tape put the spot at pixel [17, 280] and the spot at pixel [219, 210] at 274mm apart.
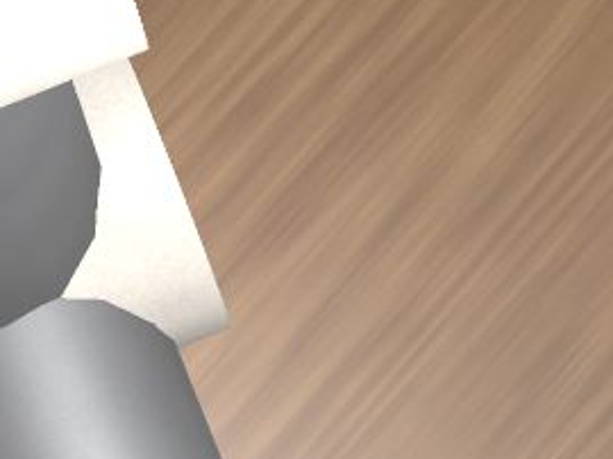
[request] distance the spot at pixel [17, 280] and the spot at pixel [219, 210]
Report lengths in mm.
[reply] 274mm
